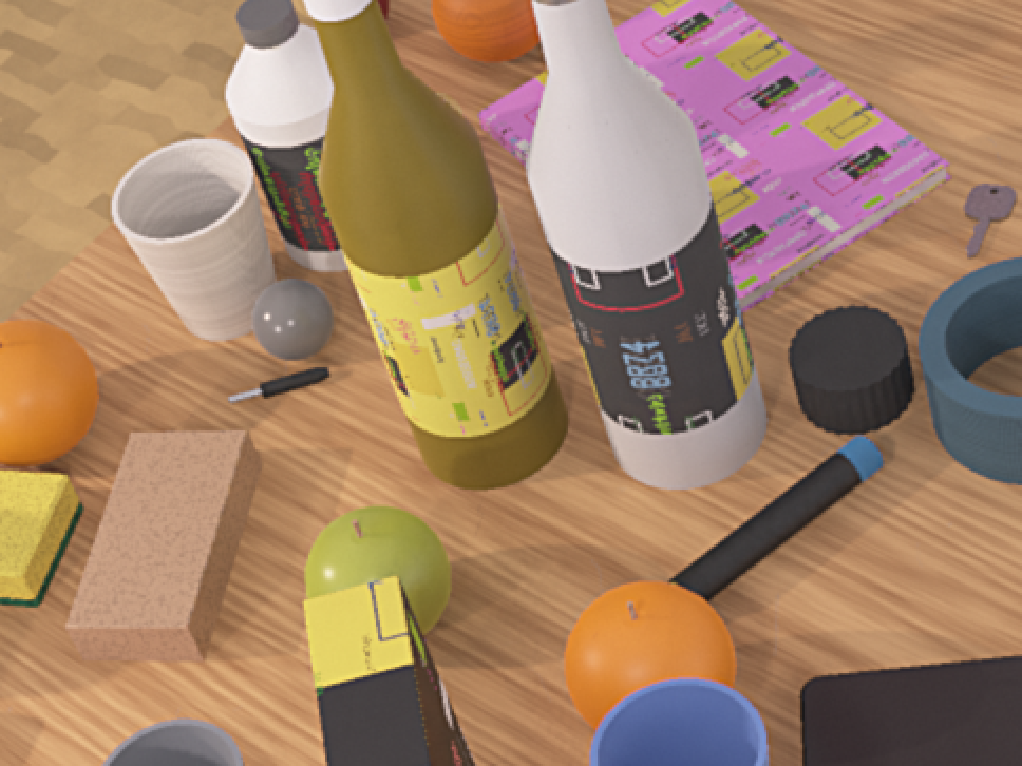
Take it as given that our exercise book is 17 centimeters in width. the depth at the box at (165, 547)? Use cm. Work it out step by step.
True span ~ 7.0 cm
Edges: (100, 526), (231, 564)
Apparent span = sqrt((231 - 100)**2 + (564 - 526)**2) = 136 px
Focal length ~ 2850 px
Distance = focal length * true span / apparent span = 2850 * 7.0 / 136 = 146.7 cm
